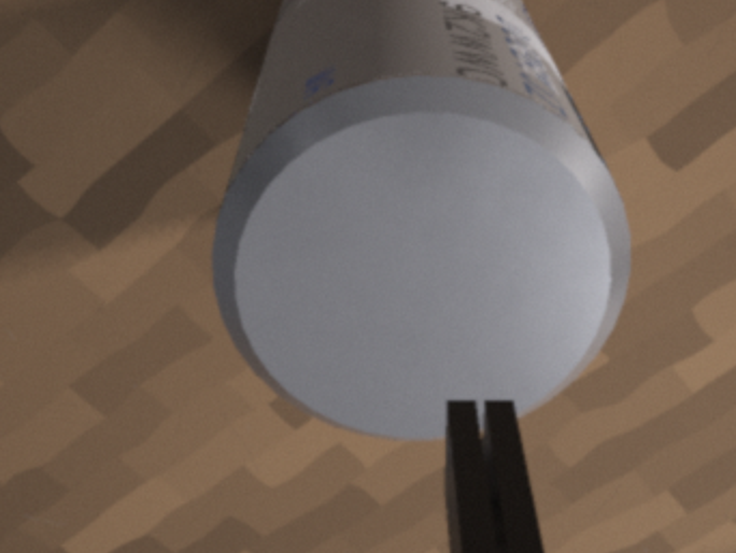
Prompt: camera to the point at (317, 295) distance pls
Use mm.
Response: 154 millimeters

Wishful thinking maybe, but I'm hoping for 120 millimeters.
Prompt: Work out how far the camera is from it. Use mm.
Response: 154 millimeters

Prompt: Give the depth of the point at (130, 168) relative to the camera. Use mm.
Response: 276 millimeters

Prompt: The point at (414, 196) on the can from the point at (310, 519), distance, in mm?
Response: 218 millimeters

